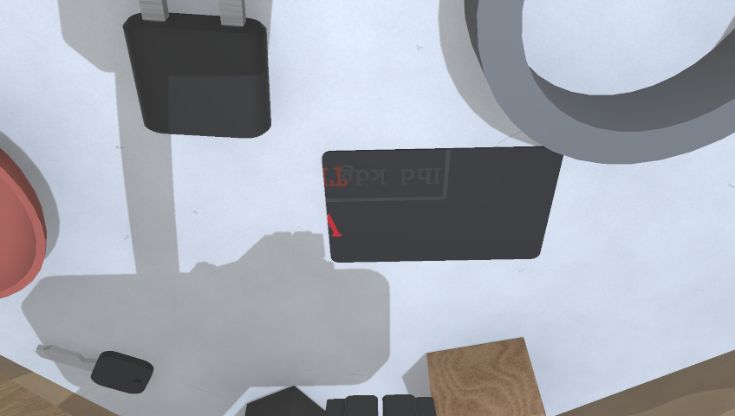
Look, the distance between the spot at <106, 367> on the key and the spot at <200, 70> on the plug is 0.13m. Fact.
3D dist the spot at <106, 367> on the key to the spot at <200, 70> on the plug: 0.13m.
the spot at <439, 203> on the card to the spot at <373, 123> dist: 0.031m.
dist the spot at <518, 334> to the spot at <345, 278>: 0.065m.
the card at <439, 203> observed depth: 0.147m.
